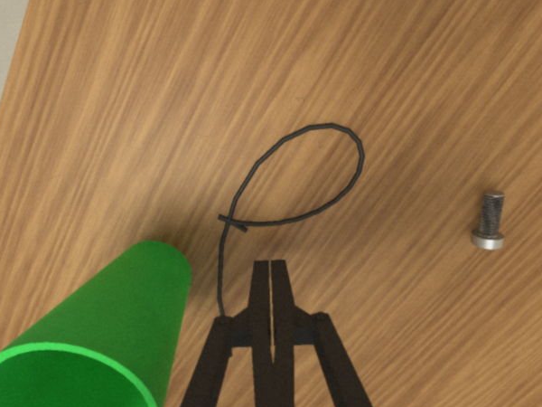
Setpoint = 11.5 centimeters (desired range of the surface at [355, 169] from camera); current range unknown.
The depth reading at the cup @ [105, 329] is 11.2 centimeters.
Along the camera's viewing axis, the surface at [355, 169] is 17.5 centimeters out.
